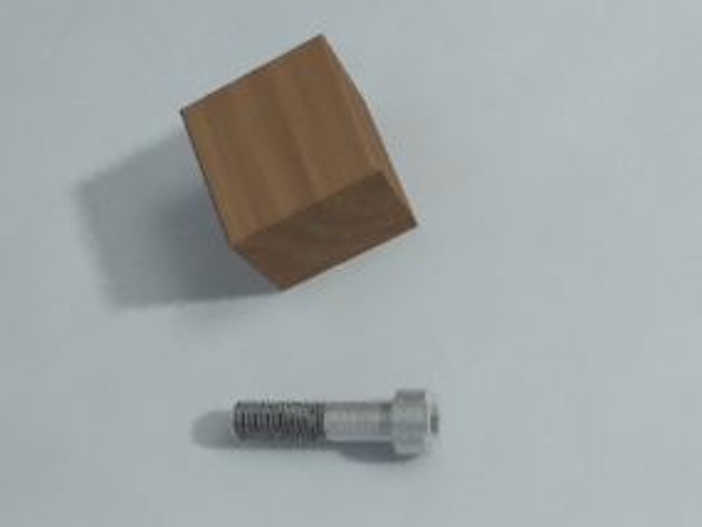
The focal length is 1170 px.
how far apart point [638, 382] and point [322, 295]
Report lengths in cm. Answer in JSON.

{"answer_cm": 9.6}

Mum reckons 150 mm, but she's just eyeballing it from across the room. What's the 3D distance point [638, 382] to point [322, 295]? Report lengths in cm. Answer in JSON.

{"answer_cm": 9.6}

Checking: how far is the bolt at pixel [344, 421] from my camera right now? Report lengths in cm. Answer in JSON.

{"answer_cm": 32.8}

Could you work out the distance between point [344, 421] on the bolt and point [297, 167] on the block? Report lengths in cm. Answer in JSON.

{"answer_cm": 7.1}

